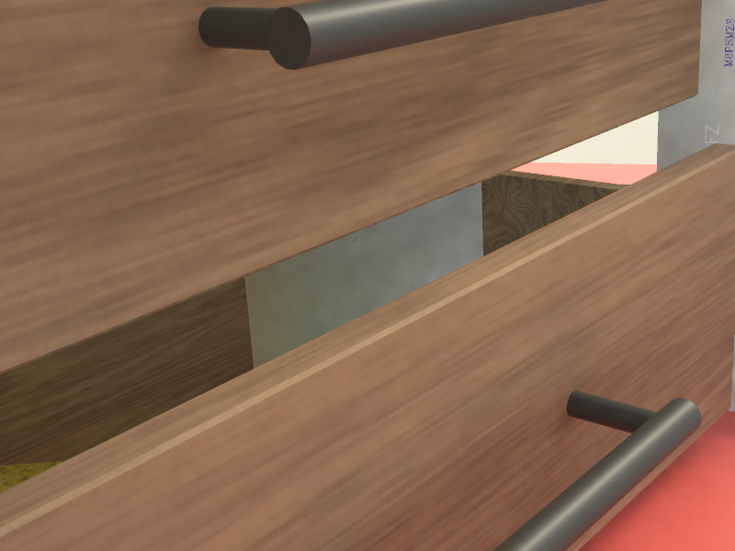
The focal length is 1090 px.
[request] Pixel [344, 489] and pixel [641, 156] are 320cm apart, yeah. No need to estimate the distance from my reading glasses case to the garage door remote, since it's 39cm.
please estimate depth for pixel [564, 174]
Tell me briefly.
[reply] Pixel [564, 174] is at a depth of 85cm.
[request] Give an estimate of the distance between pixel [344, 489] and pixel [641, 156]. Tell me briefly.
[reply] In the real scene, pixel [344, 489] and pixel [641, 156] are separated by 320cm, point to point.
